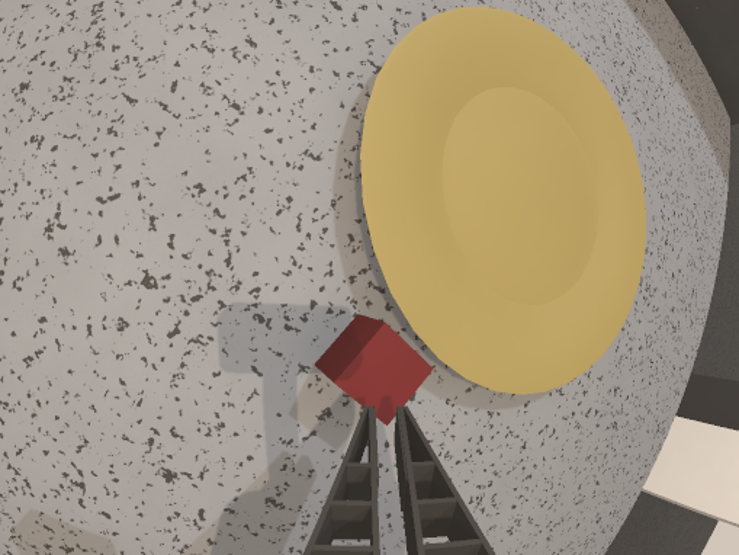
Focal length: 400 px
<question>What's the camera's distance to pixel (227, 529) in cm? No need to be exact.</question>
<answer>16</answer>
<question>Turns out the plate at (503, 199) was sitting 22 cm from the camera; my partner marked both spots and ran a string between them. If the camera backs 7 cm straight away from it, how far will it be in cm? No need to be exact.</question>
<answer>29</answer>
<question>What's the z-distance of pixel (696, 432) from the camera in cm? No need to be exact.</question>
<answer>97</answer>
